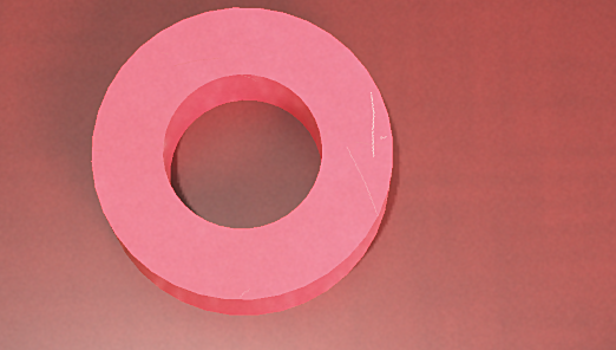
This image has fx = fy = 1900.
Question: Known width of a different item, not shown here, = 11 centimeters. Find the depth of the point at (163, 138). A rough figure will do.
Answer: 38 centimeters

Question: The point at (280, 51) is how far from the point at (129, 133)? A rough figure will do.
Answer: 3 centimeters

